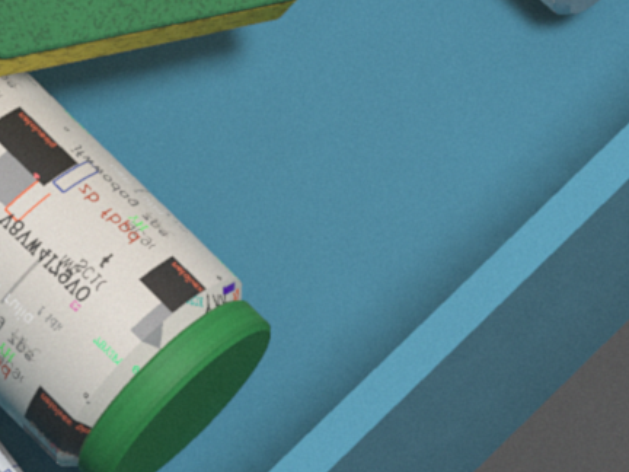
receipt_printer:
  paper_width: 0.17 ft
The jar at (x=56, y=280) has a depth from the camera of 4.2 ft.
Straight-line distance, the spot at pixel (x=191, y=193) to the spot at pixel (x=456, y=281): 0.3 ft.
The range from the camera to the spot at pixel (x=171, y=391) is 4.2 ft.
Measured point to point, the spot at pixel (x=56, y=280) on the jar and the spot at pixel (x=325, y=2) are 0.6 ft apart.
